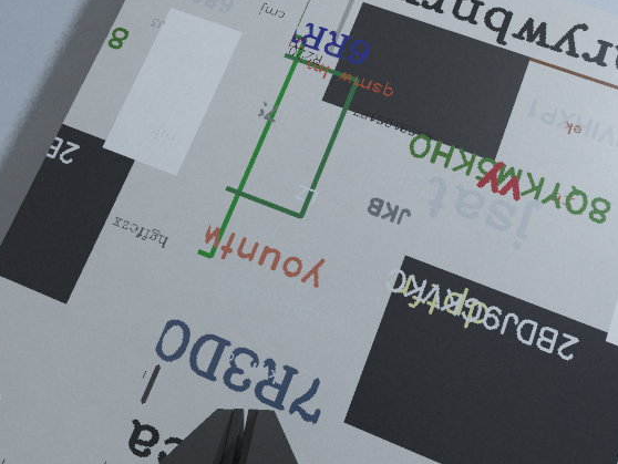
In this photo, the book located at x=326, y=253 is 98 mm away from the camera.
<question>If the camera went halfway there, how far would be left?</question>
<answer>That comes to 49 mm.</answer>
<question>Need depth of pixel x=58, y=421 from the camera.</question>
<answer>It's 92 mm away.</answer>
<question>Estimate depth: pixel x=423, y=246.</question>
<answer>It's 98 mm away.</answer>
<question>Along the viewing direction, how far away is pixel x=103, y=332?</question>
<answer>That's 95 mm.</answer>
